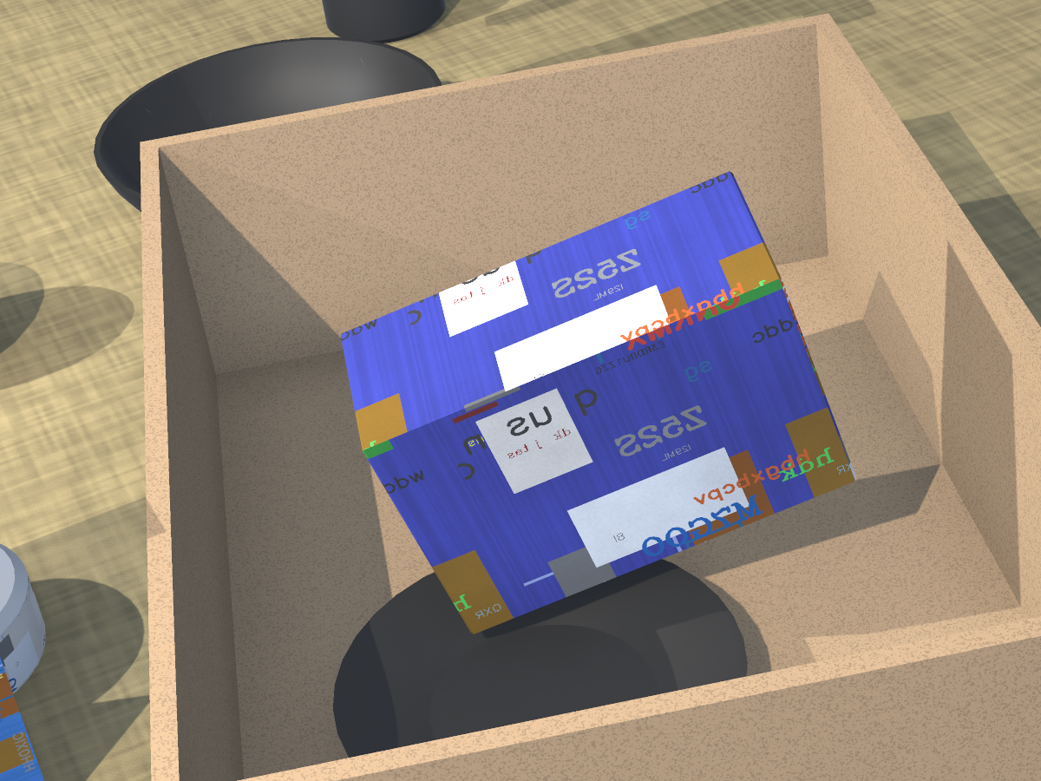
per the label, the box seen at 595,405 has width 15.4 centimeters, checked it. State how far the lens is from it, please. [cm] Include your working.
Real size ≈ 15.4 cm (from the question)
Endpoints: (386, 489), (797, 323)
Apparent size = √((797 - 386)² + (489 - 323)²) = 443 px
Focal length ≈ 2130 px
Depth = focal length · real size / apparent size = 2130 · 15.4 / 443 = 74.0 cm
